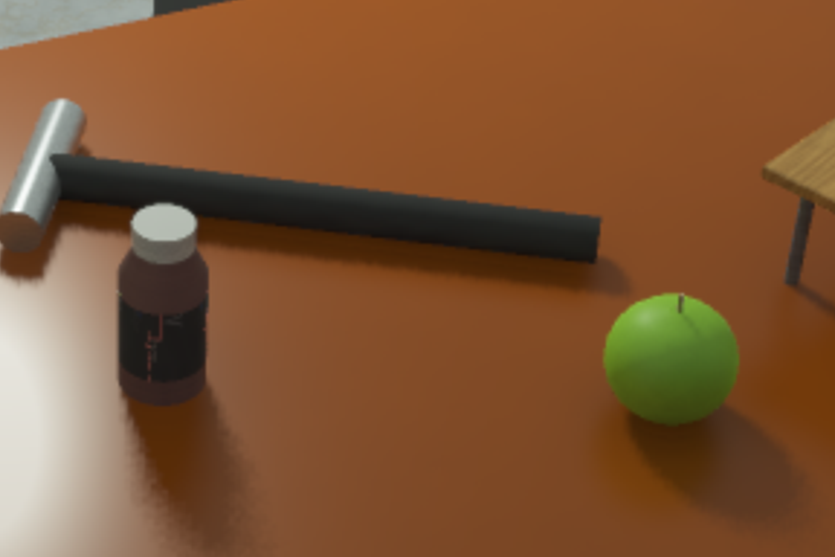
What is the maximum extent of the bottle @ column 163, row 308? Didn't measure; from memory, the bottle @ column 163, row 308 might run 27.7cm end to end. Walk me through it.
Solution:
Depth ≈ 120.0 cm
Endpoints: (163, 207), (163, 404)
Span in pixels = 404 - 207 = 197 px
Focal length ≈ 2500 px
Physical span = depth × span in pixels / focal length = 120.0 × 197 / 2500 = 9.5 cm
